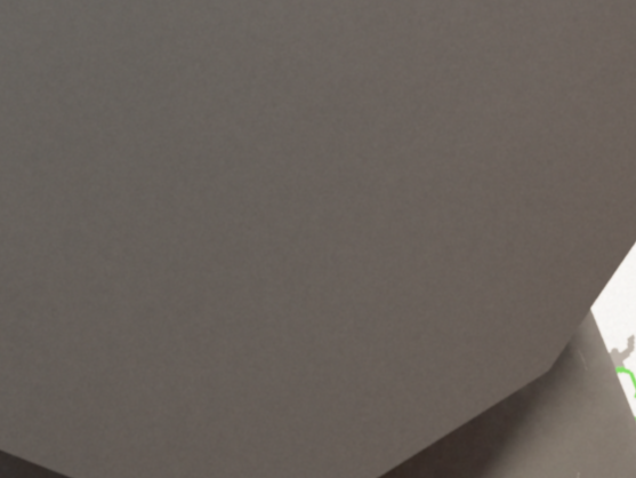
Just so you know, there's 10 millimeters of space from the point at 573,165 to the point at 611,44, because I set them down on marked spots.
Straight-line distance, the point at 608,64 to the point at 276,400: 38 millimeters.
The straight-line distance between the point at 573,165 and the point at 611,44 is 10 millimeters.
